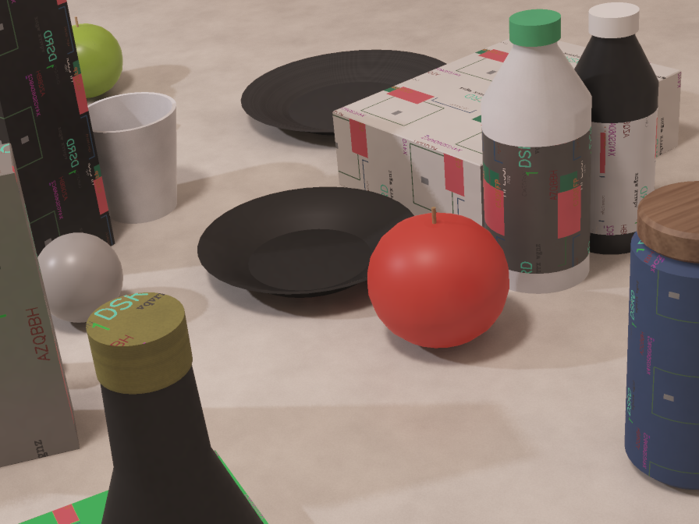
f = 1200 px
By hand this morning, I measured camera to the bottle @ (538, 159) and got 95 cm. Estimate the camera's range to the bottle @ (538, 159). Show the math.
Distance ≈ 95.0 cm (your figure)
No estimate is needed, so the answer is 95.0 cm.
